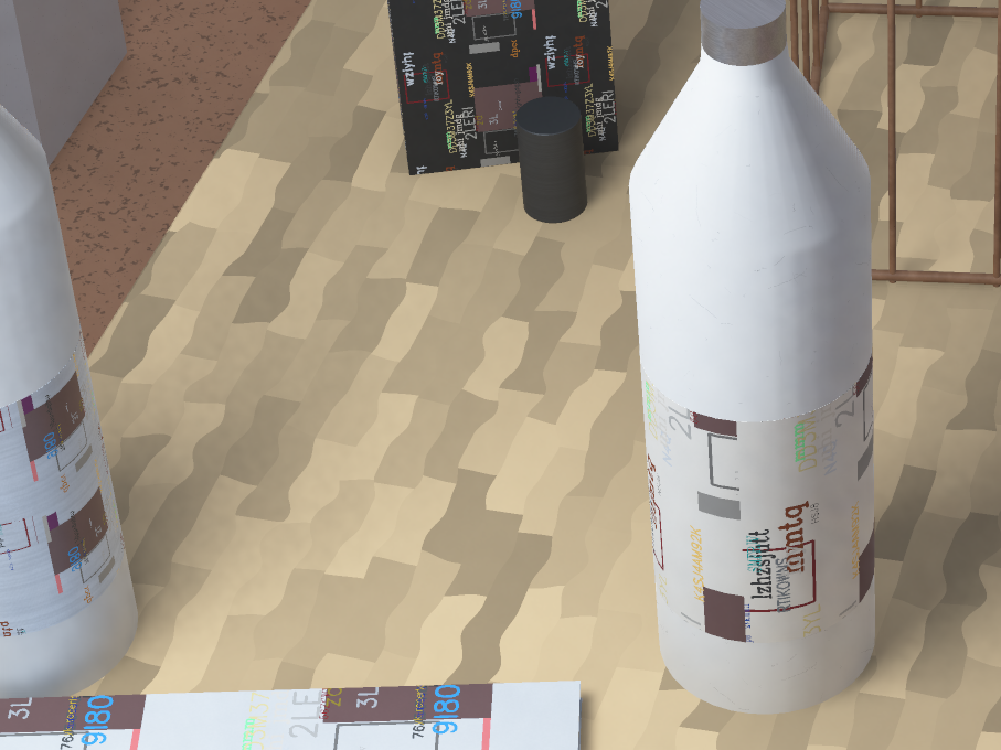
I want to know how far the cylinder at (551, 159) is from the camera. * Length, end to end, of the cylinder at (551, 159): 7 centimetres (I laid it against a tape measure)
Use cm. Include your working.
Real size ≈ 7.0 cm (from the question)
Opposite edges: (546, 97), (557, 221)
Size in the image = √((557 - 546)² + (221 - 97)²) = 124 px
Focal length ≈ 3470 px
Distance = focal length × real size / size in the image = 3470 × 7.0 / 124 = 195.9 cm
